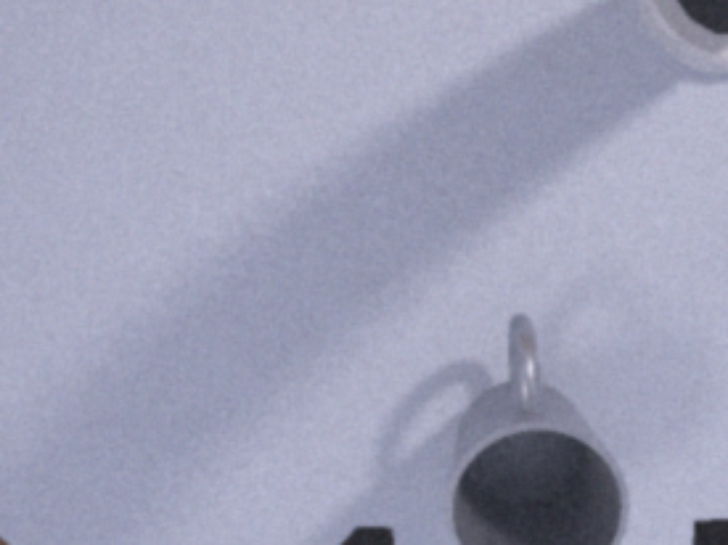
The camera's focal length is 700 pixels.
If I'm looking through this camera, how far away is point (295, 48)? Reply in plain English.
About 36.9 cm from the camera.
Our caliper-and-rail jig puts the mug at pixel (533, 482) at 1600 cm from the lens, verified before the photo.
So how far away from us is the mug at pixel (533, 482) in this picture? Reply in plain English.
It looks closer to 33.8 cm, so I'd double-check that 1600 cm.
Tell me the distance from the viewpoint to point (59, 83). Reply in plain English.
Depth: 39.5 cm.
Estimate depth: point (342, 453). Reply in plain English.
Roughly 36 cm from the viewpoint.
